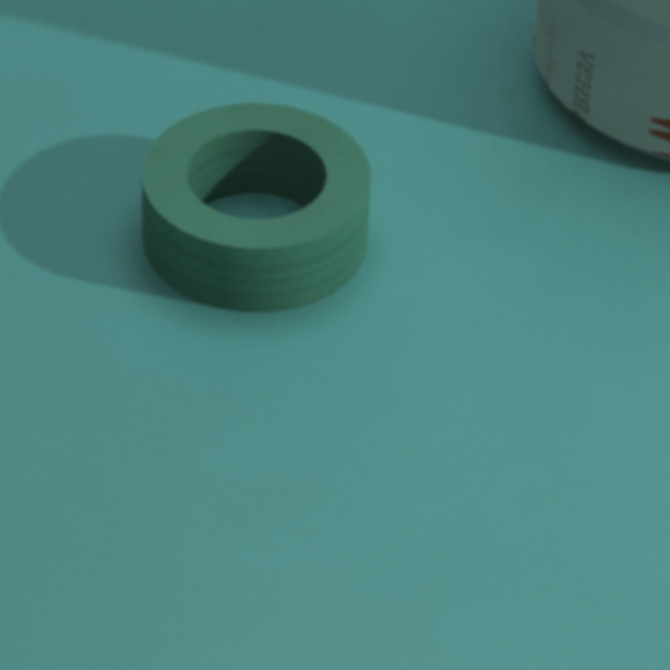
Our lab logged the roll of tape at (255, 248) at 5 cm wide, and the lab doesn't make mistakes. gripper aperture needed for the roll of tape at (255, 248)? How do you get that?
True size = 5.0 cm, as given
No estimate is needed, so the answer is 5.0 cm.
